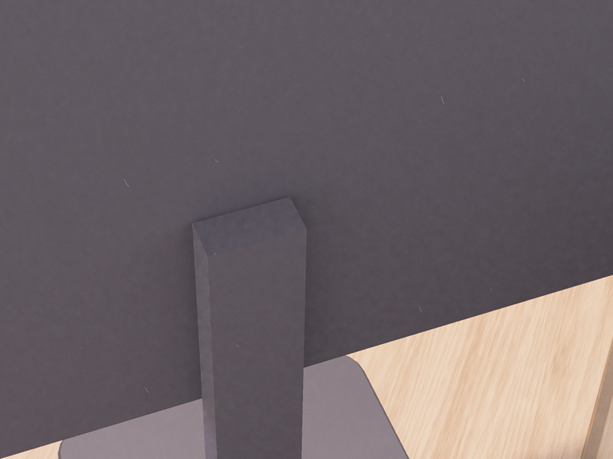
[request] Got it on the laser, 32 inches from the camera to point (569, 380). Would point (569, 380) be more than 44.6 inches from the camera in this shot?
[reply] Nope.
